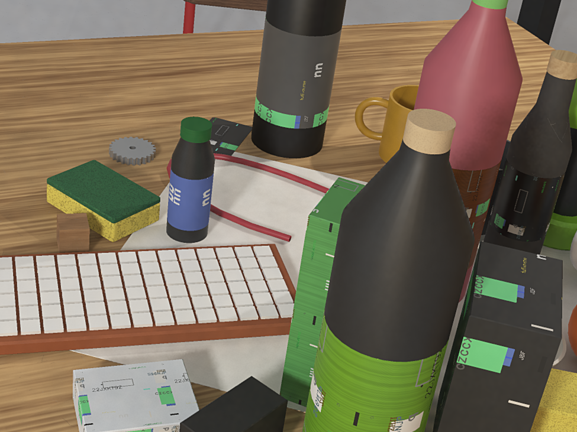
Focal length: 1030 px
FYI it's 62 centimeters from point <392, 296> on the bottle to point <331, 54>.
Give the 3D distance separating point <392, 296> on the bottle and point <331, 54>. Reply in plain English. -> That's given as 62 centimeters.
